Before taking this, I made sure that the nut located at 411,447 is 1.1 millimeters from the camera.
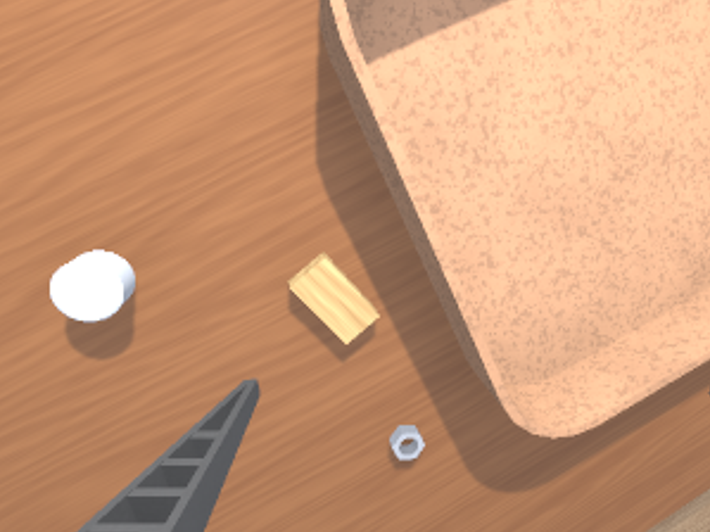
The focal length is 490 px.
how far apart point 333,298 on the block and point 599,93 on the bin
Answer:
199 millimeters
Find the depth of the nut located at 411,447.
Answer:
That 1.1 millimeters doesn't fit this picture. I'd estimate 324 millimeters.
